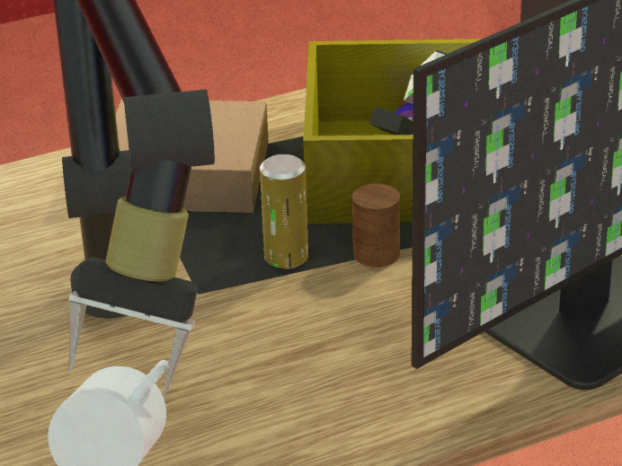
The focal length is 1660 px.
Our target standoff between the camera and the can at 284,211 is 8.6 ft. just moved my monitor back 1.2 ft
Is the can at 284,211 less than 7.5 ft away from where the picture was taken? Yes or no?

Yes.

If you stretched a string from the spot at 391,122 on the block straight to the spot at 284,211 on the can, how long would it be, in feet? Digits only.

0.7

